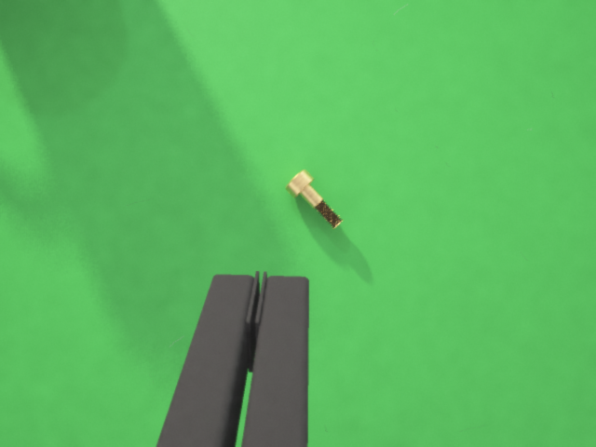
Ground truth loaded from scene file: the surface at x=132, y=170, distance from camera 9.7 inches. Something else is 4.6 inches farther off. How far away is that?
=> 14.3 inches
